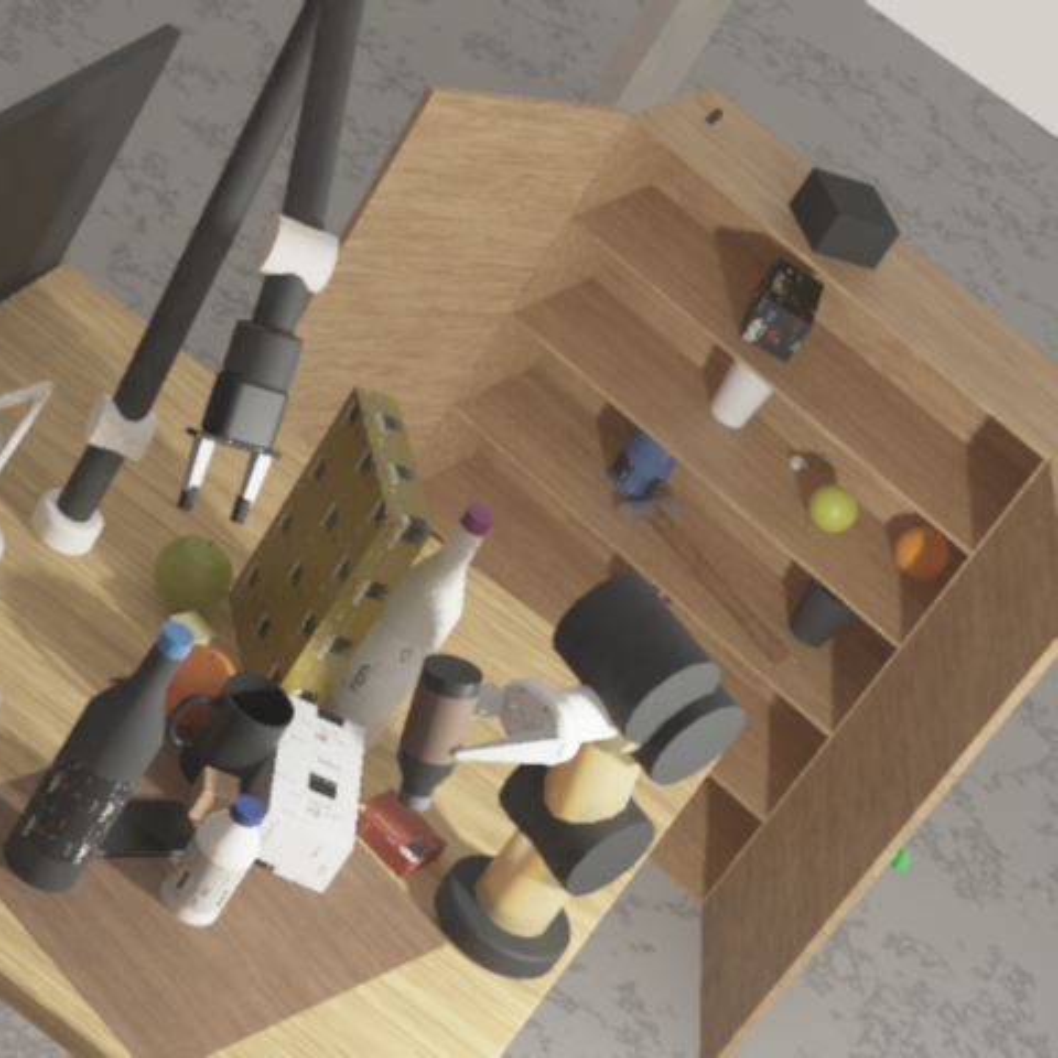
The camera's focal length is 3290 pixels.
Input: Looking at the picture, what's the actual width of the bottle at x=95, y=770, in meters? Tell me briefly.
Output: About 0.07 m.
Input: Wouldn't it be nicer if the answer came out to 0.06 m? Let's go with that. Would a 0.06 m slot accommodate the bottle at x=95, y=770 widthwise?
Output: Nope
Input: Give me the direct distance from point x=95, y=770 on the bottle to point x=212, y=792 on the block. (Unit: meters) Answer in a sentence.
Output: My estimate is 0.26 m.
